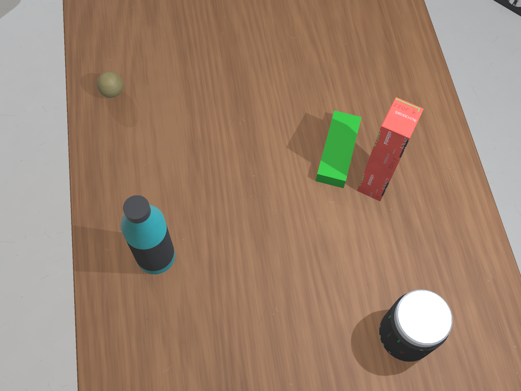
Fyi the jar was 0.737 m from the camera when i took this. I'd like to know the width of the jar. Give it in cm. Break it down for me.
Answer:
Distance from the camera ≈ 73.7 cm (from the question)
Edges: (393, 303), (437, 347)
Size in the image = sqrt((437 - 393)^2 + (347 - 303)^2) = 62 px
Focal length ≈ 620 px
Real size = distance from the camera * size in the image / focal length = 73.7 * 62 / 620 = 7.4 cm
